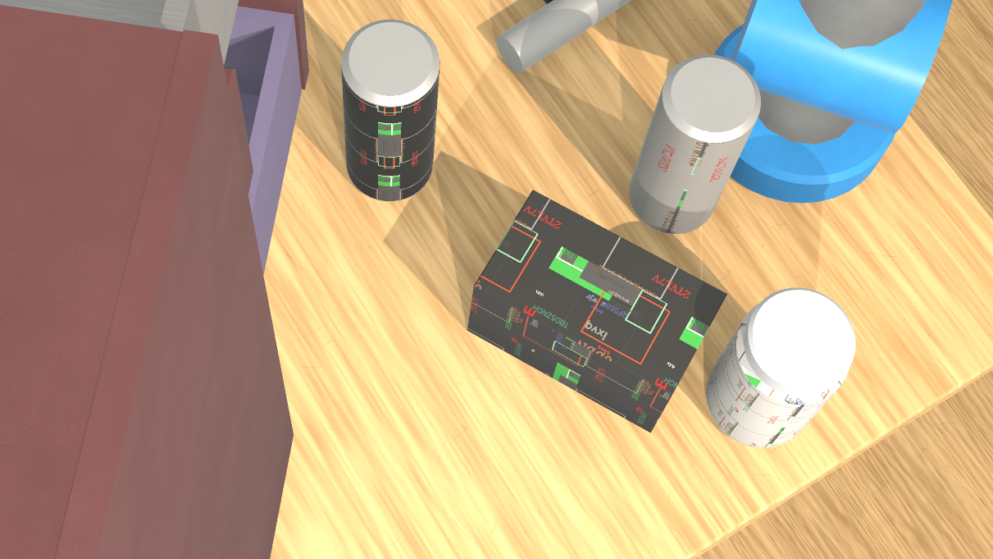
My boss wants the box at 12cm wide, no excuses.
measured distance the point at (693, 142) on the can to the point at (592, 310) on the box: 10.5cm.
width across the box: 12.1cm.
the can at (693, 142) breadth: 5.1cm.
